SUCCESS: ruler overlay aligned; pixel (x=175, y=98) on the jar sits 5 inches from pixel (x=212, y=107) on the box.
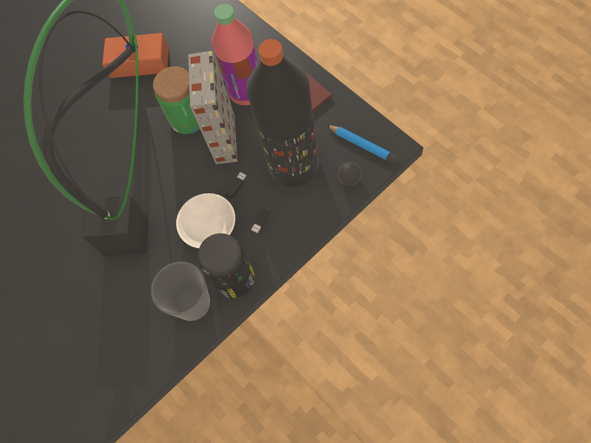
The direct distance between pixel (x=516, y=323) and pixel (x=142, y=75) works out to 46 inches.
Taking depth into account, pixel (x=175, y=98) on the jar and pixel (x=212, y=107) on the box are 5 inches apart.
